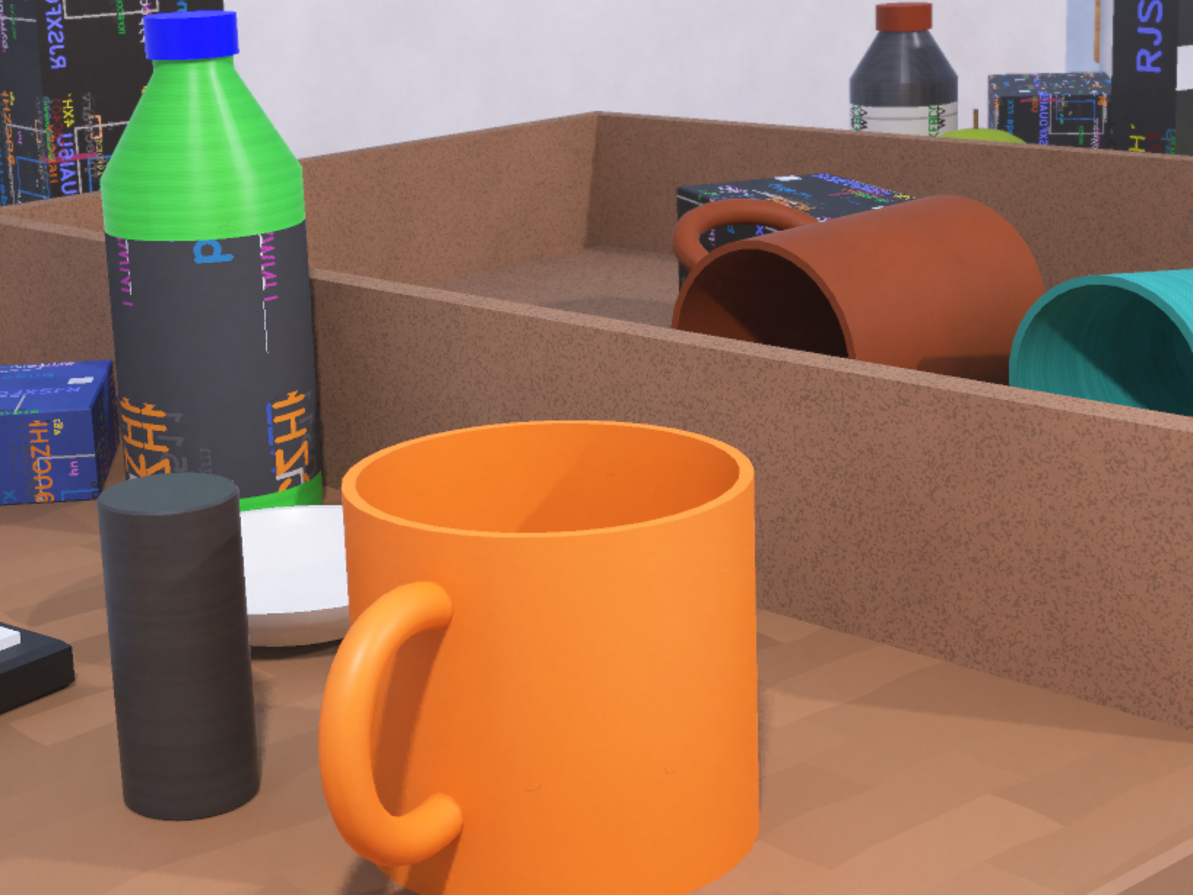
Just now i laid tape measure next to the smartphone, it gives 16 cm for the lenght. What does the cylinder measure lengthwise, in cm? 8.1 cm
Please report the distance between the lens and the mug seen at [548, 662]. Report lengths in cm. 43.4 cm
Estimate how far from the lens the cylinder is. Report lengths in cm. 48.9 cm
